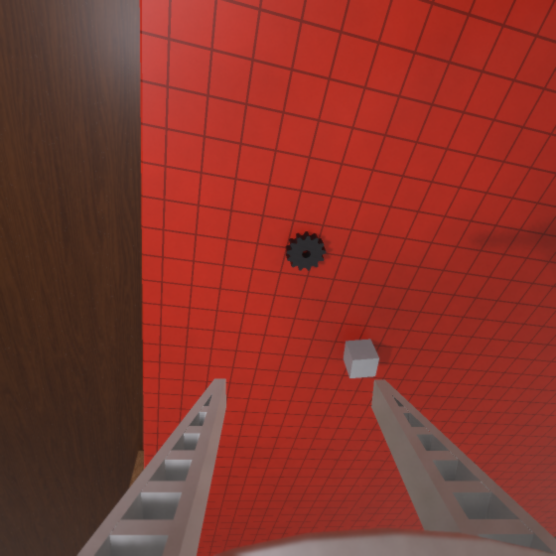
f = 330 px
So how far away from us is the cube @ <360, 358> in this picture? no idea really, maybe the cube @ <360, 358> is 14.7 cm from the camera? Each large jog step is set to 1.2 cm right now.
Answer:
Approximately 44.4 cm.
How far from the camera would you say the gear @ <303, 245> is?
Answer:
Approximately 36.7 cm.
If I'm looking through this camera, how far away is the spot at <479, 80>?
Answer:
Approximately 30.4 cm.
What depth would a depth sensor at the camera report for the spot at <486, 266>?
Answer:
Approximately 42.2 cm.
